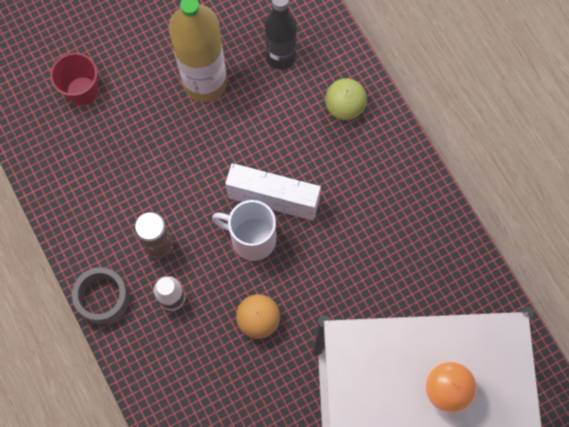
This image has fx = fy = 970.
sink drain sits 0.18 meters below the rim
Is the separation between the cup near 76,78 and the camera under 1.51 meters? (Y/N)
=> N.
